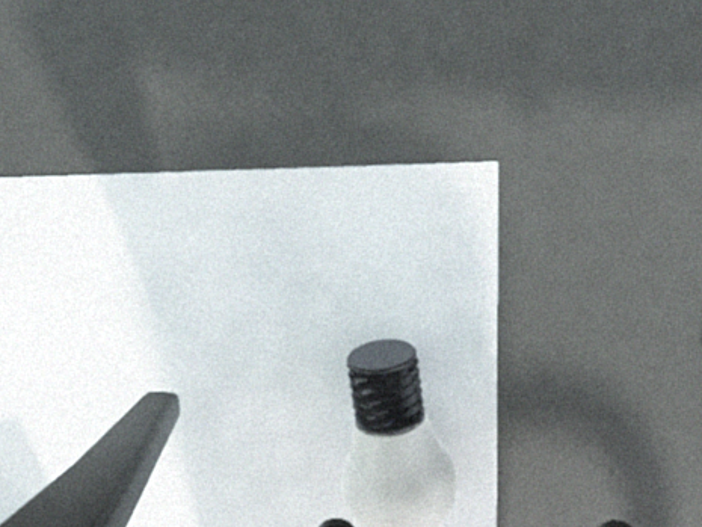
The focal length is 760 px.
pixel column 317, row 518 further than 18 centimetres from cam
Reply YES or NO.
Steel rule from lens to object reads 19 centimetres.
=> YES
